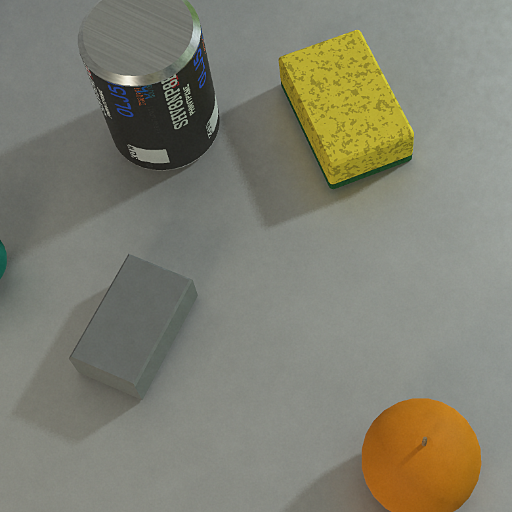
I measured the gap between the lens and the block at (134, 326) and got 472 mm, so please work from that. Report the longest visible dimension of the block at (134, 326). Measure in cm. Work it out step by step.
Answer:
Depth ~ 47.2 cm (from the question)
Edge pixels: (103, 383), (164, 269)
Size in pixels = sqrt((164 - 103)**2 + (383 - 269)**2) = 129 px
Focal length ~ 1090 px
Physical size = depth * size in pixels / focal length = 47.2 * 129 / 1090 = 5.6 cm
